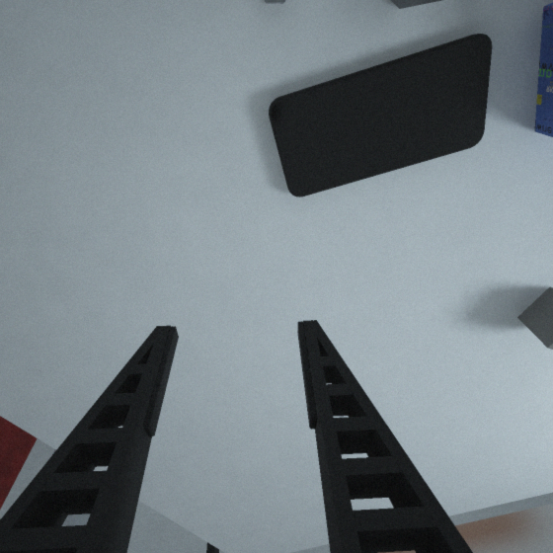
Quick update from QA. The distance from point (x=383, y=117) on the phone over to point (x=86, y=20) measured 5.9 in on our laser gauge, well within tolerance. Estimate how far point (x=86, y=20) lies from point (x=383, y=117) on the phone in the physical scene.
5.9 in

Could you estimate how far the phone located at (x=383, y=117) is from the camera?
7.1 in

